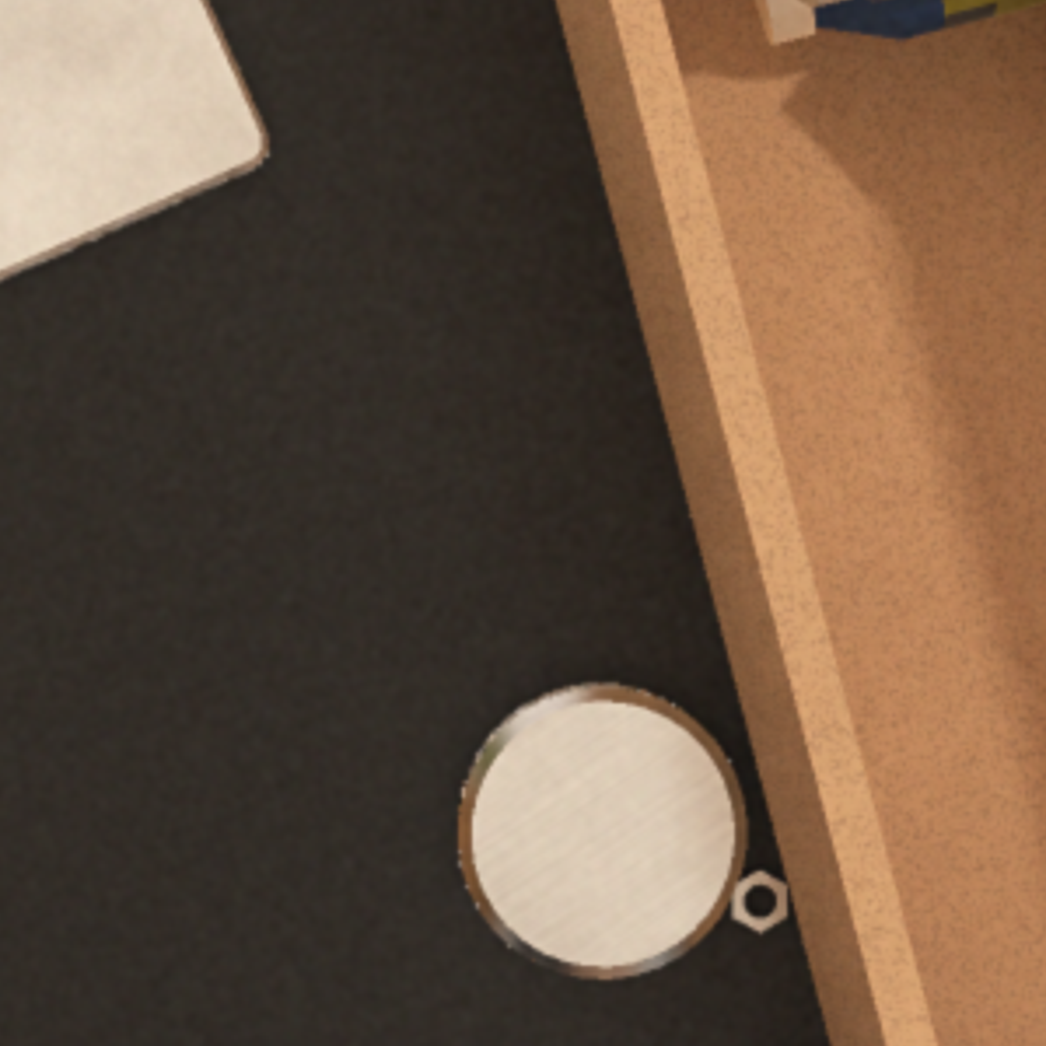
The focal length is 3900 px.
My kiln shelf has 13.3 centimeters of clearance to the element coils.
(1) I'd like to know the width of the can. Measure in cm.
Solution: 8.5 cm, roughly.
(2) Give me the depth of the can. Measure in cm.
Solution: About 113.9 cm.
